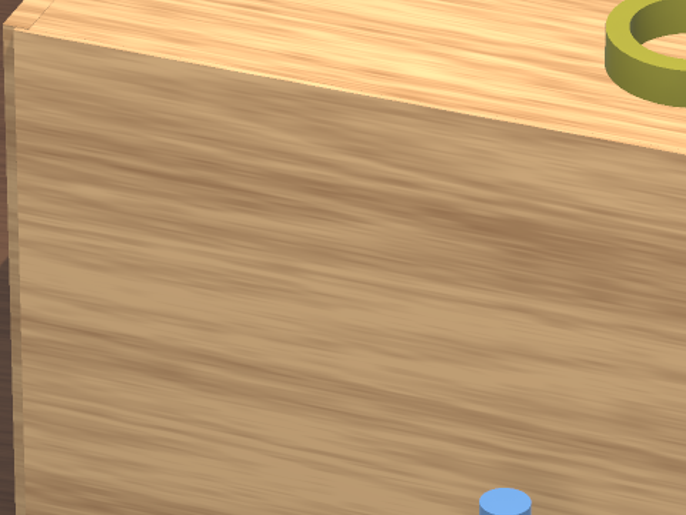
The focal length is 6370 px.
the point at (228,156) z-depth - 12.1 feet.
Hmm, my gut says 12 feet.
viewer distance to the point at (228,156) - 12.1 feet.
